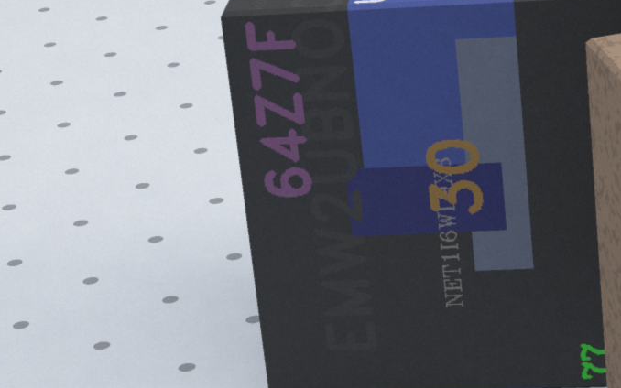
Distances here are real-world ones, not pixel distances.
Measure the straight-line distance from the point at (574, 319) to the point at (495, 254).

around 1.9 centimeters

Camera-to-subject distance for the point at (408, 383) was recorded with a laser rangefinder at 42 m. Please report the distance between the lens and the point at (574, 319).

around 41.3 centimeters

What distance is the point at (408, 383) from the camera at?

That 42 m doesn't fit this picture. I'd estimate 42.3 centimeters.

